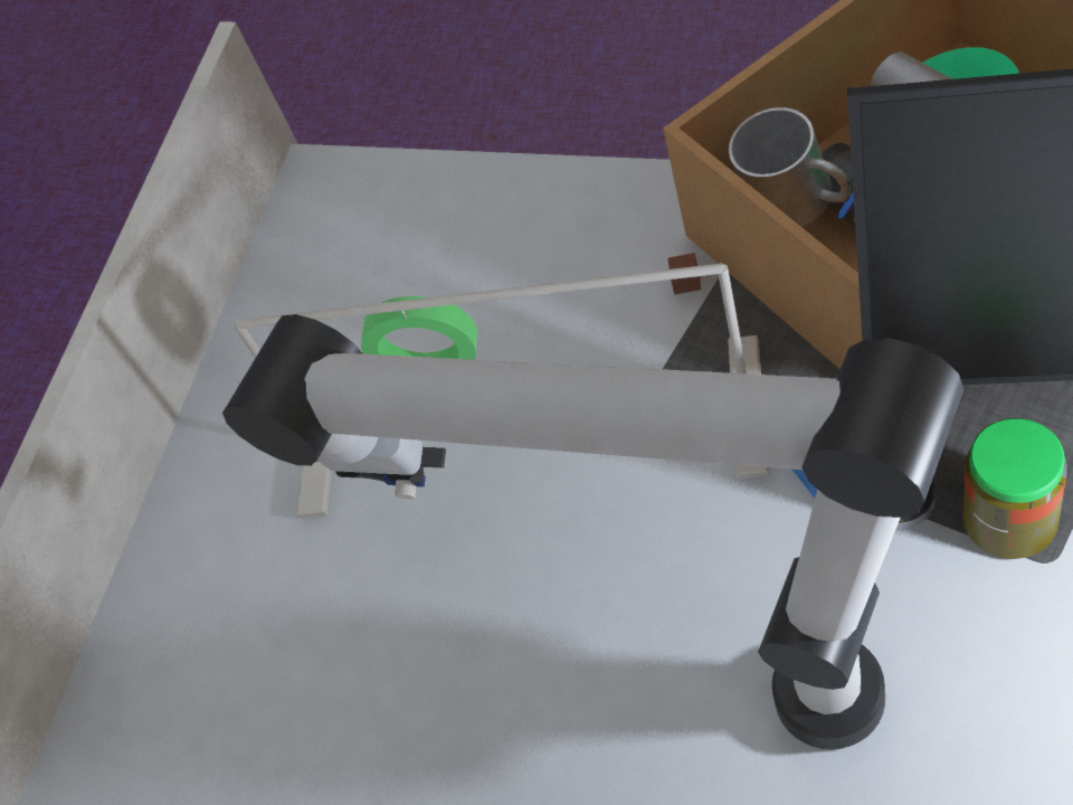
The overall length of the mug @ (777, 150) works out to 0.12 metres.
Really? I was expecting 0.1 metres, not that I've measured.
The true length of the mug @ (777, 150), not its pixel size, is 0.12 metres.
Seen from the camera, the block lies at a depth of 1.55 metres.
